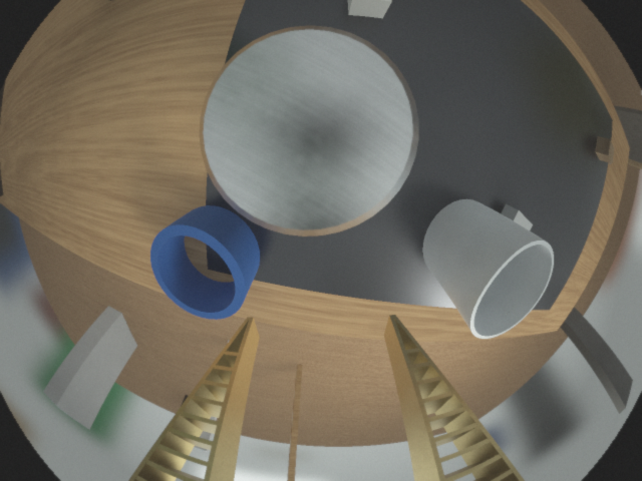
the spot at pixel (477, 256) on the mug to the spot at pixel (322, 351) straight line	1453 mm
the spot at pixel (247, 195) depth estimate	67 mm
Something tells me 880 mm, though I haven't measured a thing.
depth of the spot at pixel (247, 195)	67 mm
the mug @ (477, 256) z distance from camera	121 mm
